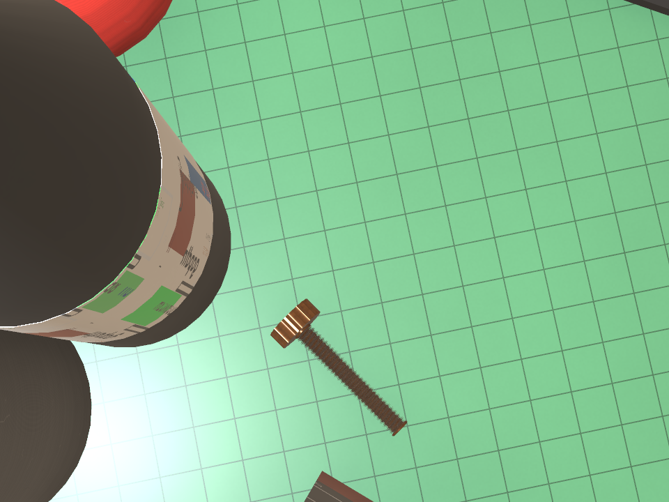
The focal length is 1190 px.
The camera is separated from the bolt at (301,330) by 33 centimetres.
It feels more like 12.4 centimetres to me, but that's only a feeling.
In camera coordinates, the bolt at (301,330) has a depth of 33 centimetres.
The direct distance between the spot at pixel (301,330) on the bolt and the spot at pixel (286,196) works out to 4.1 centimetres.
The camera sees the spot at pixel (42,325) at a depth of 23.3 centimetres.
